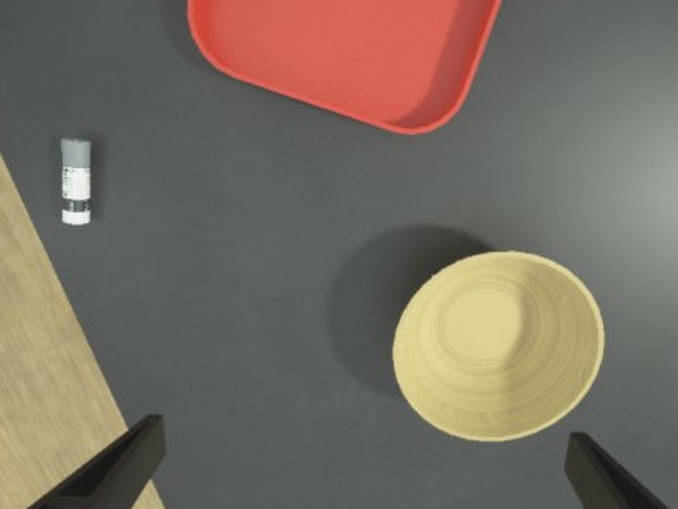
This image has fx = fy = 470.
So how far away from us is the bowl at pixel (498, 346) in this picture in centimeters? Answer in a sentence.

The bowl at pixel (498, 346) is at a depth of 31.8 cm.

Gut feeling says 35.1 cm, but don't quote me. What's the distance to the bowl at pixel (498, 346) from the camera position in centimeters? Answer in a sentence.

The camera is separated from the bowl at pixel (498, 346) by 31.8 cm.

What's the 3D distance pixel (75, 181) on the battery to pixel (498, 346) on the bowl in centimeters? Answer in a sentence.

The Euclidean distance from pixel (75, 181) on the battery to pixel (498, 346) on the bowl measures 28.8 cm.

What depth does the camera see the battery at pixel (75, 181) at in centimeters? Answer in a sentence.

The depth at the battery at pixel (75, 181) is 29.3 cm.

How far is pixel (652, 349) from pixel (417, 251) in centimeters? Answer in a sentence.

The direct distance between pixel (652, 349) and pixel (417, 251) works out to 18.2 cm.

